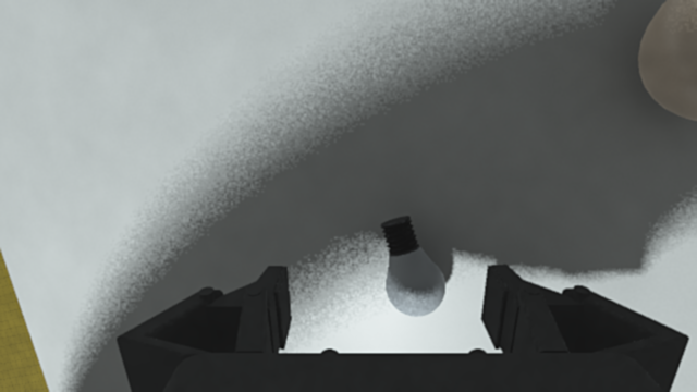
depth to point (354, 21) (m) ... 0.173
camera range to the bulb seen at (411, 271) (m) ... 0.157
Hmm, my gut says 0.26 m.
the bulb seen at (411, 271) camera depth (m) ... 0.157
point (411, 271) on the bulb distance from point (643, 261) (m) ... 0.093
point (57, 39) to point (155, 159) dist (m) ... 0.092
